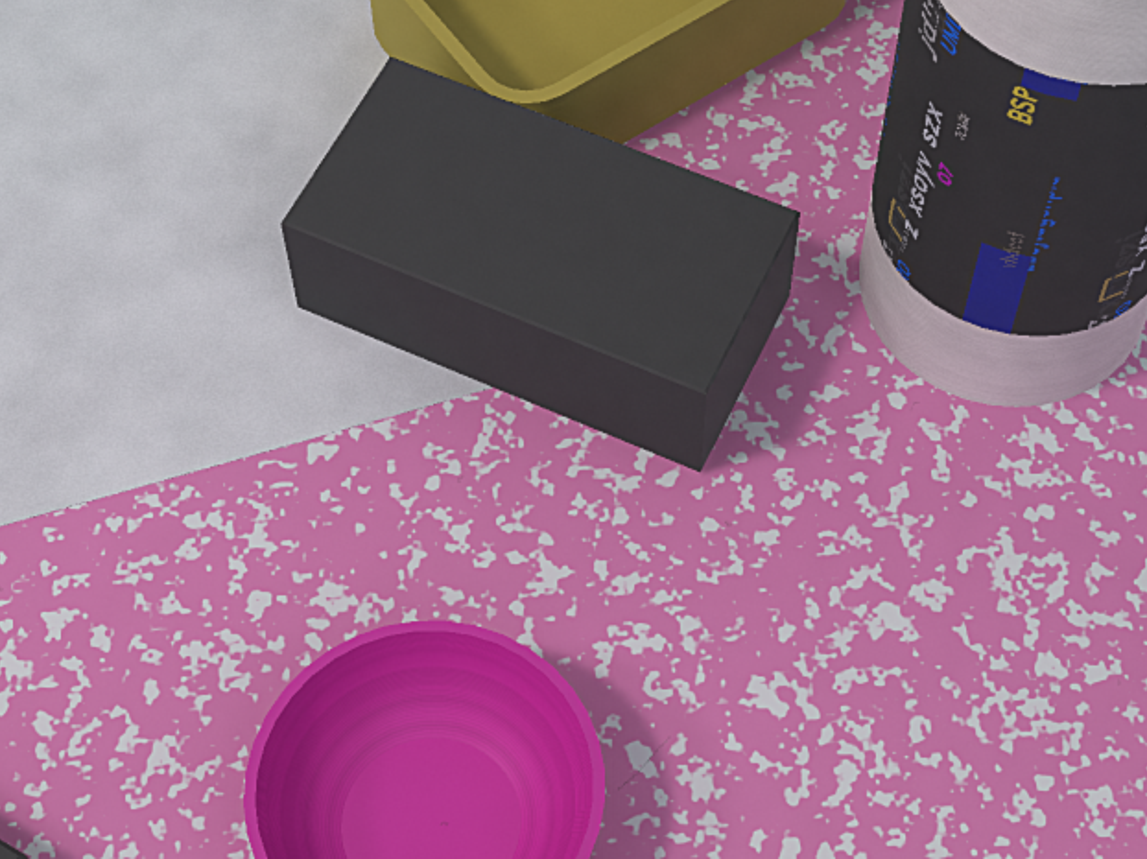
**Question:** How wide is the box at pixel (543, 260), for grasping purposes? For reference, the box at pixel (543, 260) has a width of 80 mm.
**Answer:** 80 mm

